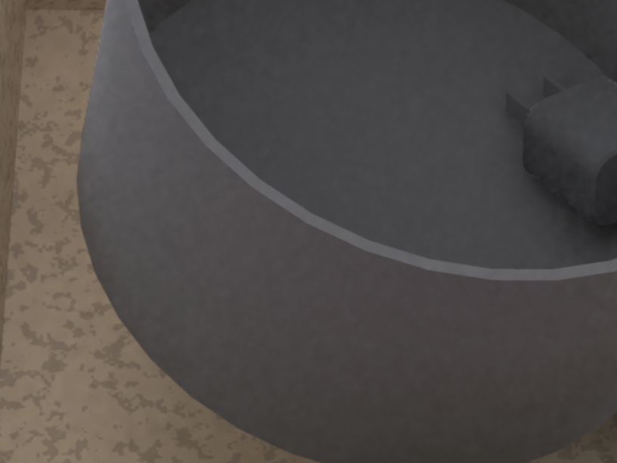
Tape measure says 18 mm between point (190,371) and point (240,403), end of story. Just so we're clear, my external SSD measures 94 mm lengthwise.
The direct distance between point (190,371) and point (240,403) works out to 18 mm.
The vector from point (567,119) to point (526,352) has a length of 121 mm.
